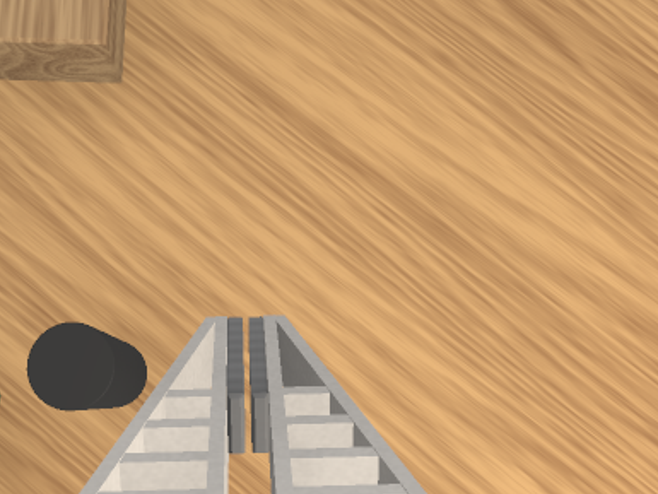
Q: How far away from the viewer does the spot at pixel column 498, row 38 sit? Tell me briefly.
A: The depth is 33.3cm.
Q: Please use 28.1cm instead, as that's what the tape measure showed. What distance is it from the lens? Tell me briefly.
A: The stated value is 28.1cm.
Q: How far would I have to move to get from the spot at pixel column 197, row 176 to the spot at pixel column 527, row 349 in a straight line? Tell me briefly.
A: Straight line: 10.4cm.
